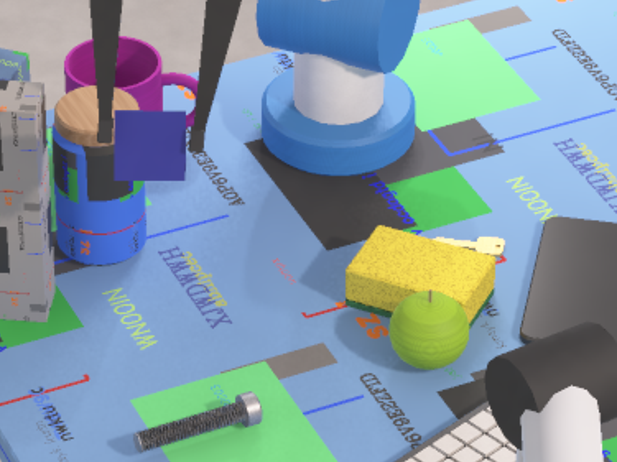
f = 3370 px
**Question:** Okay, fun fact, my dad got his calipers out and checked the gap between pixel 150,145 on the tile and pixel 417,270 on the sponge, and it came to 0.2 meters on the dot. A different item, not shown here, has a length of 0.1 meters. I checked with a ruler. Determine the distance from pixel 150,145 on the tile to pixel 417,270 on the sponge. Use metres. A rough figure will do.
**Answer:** 0.2 meters.

